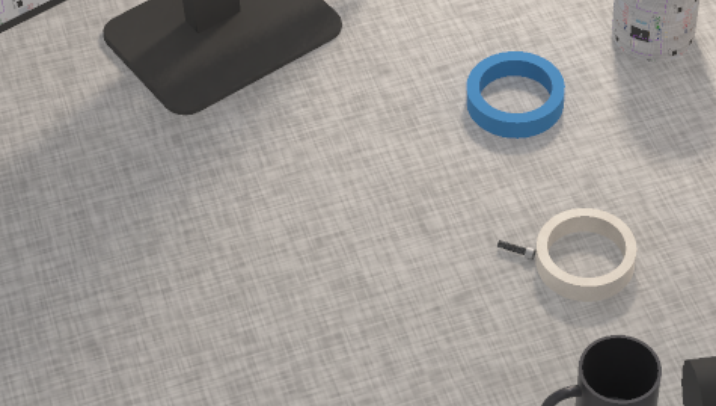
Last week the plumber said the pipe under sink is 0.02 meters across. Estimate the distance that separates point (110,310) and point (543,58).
Straight line: 0.52 meters.
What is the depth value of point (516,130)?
Point (516,130) sits about 1.88 meters away.
